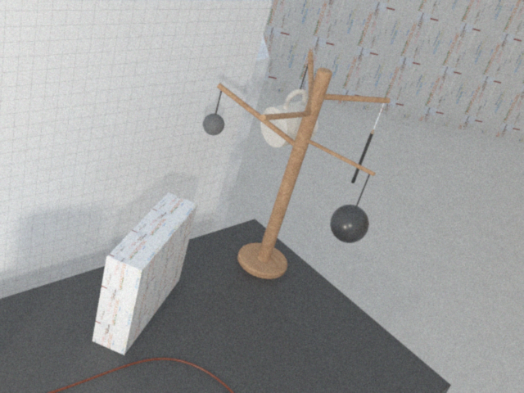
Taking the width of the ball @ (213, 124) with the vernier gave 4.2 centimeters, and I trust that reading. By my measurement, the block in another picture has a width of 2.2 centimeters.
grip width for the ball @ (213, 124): 4.2 centimeters
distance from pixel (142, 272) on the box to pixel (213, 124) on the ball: 39.2 centimeters
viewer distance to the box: 106.5 centimeters
